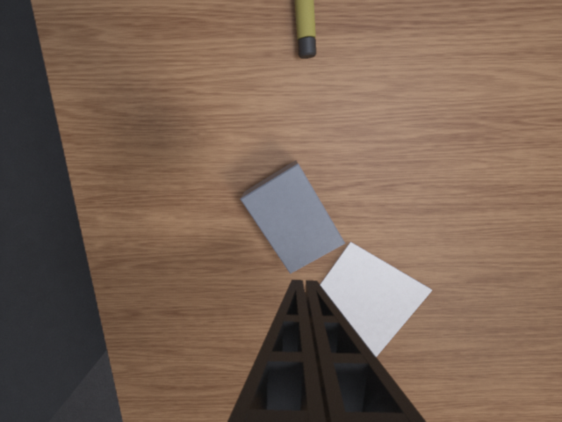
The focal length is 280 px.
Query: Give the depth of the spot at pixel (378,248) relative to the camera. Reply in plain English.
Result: Somewhere near 21.1 cm.
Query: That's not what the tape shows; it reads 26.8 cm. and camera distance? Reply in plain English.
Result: The camera is 26.8 cm from the spot at pixel (378,248).
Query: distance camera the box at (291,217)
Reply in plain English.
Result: It's 22.6 cm away.
